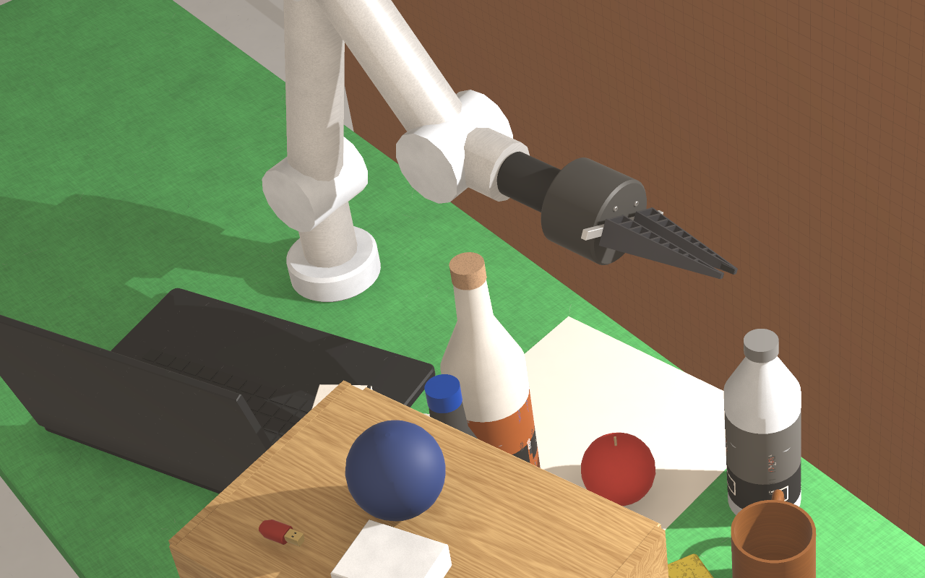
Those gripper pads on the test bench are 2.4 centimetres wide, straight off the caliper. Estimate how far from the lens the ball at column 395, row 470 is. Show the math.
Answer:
Actual size ≈ 7.2 cm
Edge pixels: (359, 506), (431, 434)
Size in the image = √((431 - 359)² + (506 - 434)²) = 102 px
Focal length ≈ 1730 px
Distance = focal length × actual size / size in the image = 1730 × 7.2 / 102 = 122.1 cm
